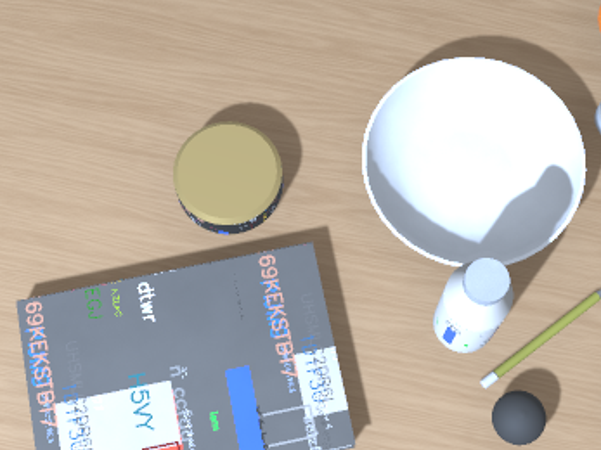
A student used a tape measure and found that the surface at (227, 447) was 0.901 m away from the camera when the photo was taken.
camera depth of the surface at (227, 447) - 0.901 m
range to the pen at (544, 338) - 0.938 m
